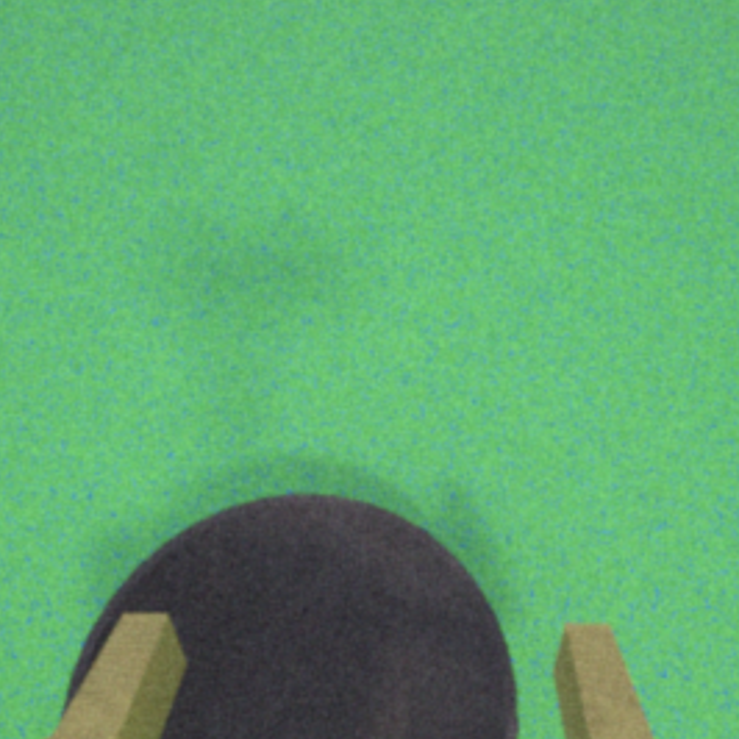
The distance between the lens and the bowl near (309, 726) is 0.167m.
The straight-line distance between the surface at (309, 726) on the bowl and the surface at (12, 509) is 0.129m.
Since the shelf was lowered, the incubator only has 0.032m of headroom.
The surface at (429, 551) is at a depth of 0.166m.
